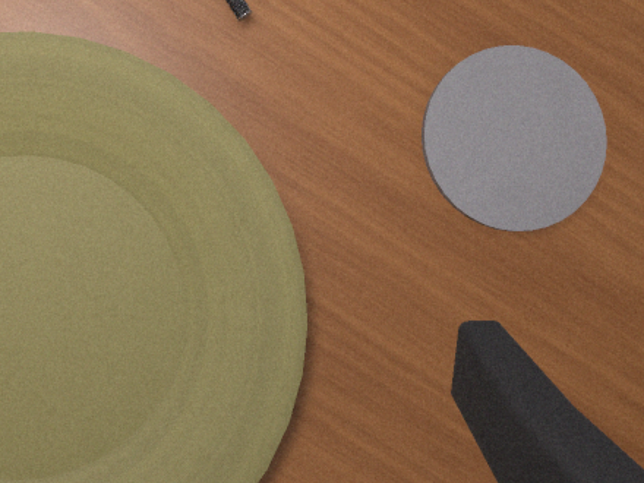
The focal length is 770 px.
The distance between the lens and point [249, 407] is 331mm.
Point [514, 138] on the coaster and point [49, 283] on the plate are 220mm apart.
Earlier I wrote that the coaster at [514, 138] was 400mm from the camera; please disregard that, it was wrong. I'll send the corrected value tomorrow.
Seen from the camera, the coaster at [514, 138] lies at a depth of 371mm.
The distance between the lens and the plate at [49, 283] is 324mm.
